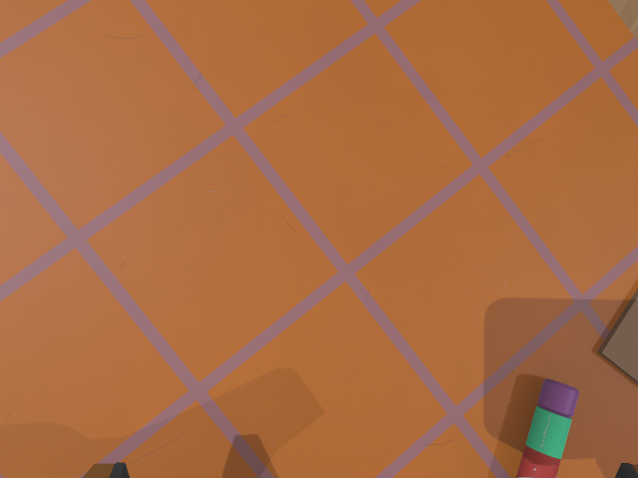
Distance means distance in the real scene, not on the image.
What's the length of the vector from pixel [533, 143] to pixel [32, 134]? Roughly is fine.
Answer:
16 cm.
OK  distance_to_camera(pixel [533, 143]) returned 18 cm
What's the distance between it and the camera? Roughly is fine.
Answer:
18 cm.
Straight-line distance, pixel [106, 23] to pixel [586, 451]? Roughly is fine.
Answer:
21 cm.
